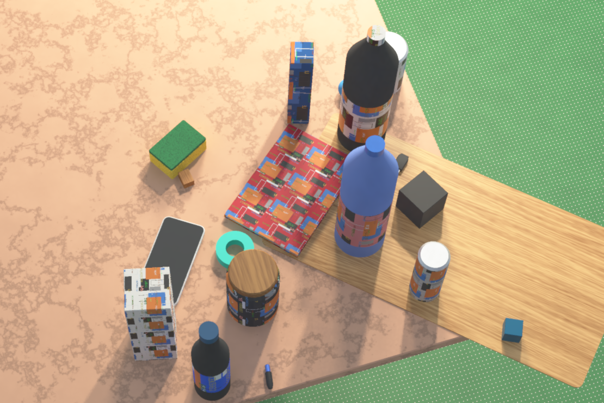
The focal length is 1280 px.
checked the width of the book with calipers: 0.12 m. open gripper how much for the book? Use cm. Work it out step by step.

Physical size ≈ 12.0 cm (as stated)
No estimate is needed, so the answer is 12.0 cm.
